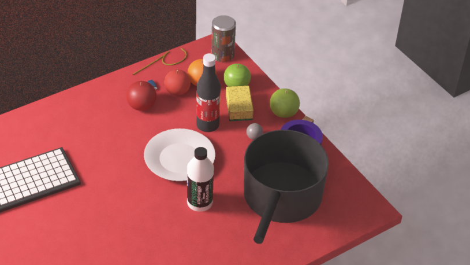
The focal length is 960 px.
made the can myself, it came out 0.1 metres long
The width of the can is 0.05 metres.
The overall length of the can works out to 0.1 metres.
